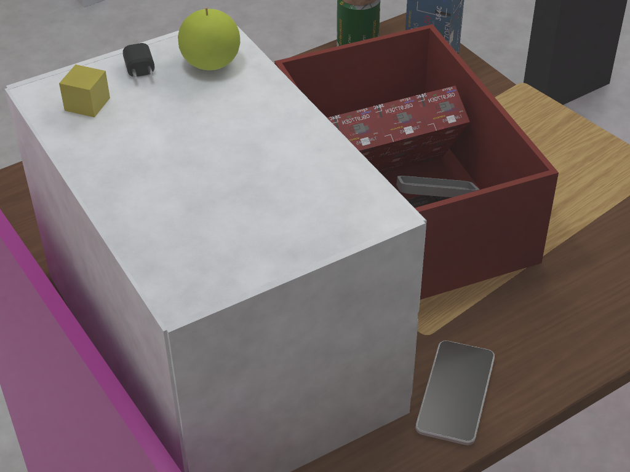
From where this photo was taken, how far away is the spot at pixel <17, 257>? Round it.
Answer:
1.4 m.
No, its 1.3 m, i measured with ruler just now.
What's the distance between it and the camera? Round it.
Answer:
1.3 m.
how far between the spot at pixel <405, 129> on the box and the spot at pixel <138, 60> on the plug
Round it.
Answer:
0.4 m.
